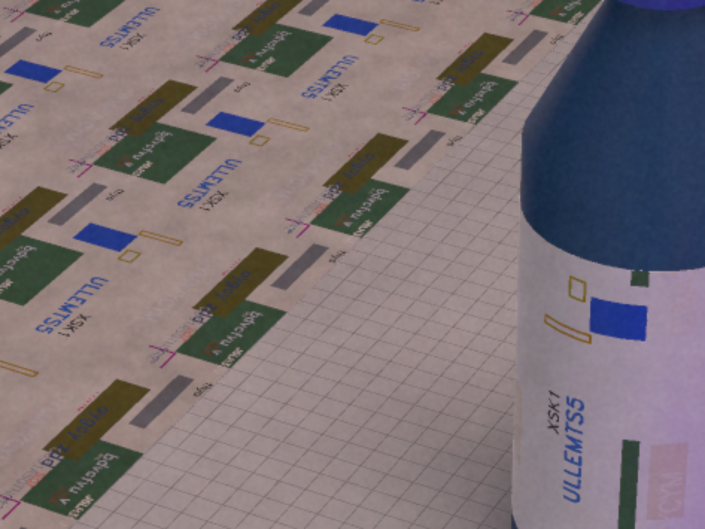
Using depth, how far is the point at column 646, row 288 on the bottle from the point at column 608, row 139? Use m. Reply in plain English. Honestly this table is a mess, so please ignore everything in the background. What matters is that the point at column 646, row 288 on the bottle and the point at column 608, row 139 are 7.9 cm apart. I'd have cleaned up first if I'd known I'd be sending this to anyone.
Based on your figure, 0.079 m.
